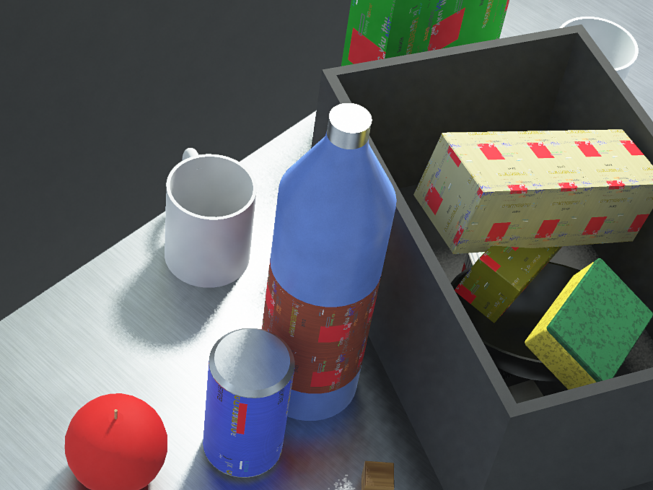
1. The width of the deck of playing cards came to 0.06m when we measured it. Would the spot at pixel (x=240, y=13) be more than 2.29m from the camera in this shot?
No
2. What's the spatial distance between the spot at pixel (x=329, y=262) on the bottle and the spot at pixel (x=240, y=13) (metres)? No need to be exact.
0.93m
